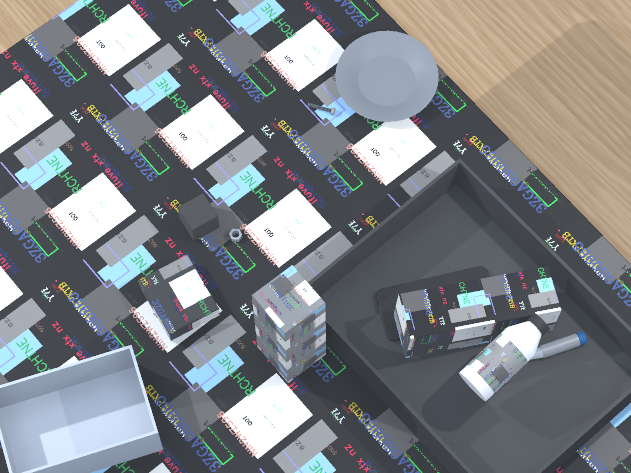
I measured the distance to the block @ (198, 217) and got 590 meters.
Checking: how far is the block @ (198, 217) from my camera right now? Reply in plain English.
590 meters can't be right. It looks like about 2.59 meters.

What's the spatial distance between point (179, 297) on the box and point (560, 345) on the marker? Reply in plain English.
I get 0.53 meters.

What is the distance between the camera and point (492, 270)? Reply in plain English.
It's 2.6 meters away.

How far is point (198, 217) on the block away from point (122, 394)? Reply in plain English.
~0.27 meters

